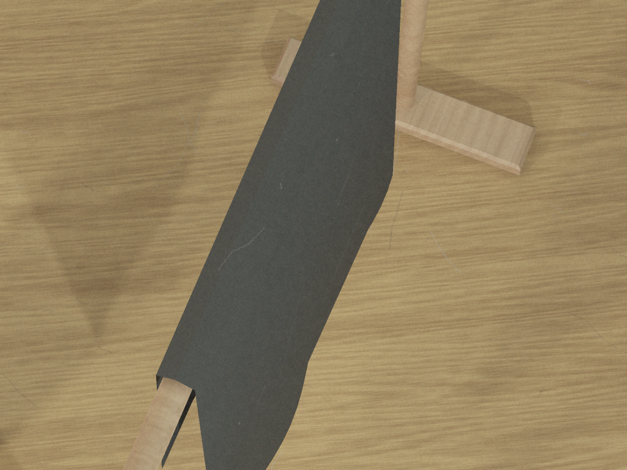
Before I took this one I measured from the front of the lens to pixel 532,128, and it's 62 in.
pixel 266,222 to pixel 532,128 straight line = 20.4 in.
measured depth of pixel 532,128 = 62 in.
